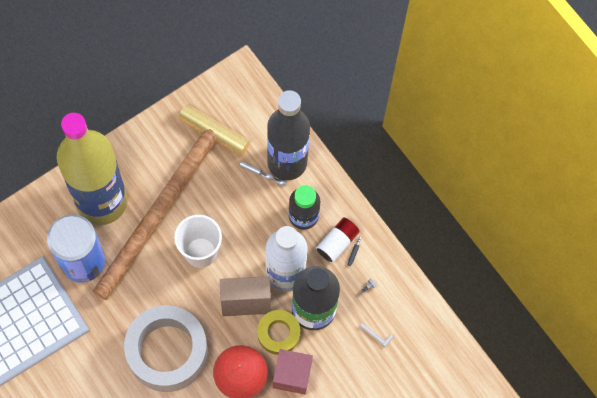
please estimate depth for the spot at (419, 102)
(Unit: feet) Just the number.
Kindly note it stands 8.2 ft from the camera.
8.2
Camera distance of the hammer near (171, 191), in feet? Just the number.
6
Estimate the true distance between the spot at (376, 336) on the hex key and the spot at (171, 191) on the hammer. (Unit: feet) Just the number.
1.1
